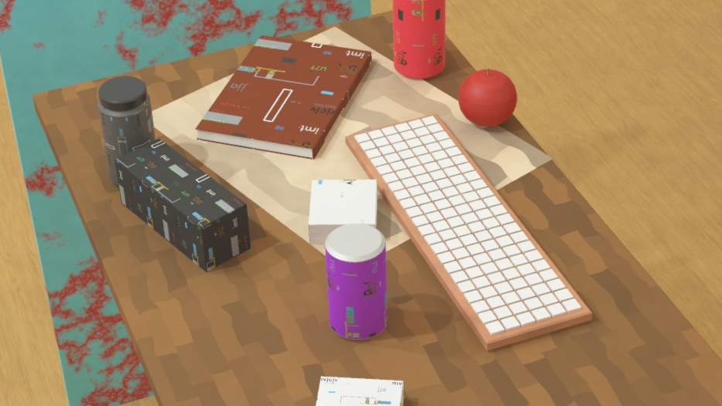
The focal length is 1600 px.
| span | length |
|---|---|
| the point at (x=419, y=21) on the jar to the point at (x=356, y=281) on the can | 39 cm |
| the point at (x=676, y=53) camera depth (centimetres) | 279 |
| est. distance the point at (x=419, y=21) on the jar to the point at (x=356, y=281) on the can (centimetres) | 39 |
